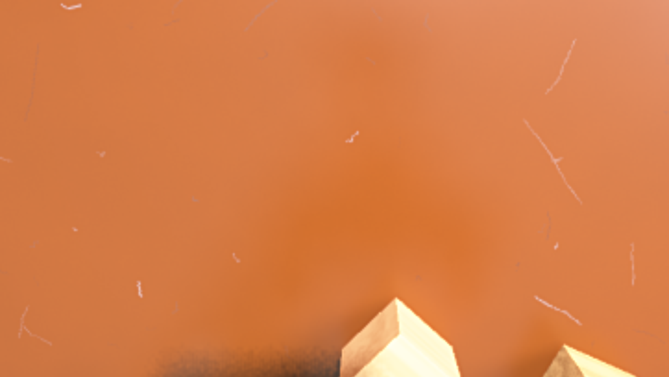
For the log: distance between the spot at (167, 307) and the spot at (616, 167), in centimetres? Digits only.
13.2
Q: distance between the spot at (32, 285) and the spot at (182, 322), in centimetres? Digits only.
4.4
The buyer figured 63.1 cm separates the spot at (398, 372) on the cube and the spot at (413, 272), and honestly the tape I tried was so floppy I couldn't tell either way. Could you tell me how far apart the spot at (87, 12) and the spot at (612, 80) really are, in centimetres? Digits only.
13.5
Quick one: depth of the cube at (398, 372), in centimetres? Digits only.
14.4
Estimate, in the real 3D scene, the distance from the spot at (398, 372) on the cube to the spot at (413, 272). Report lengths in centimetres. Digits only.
3
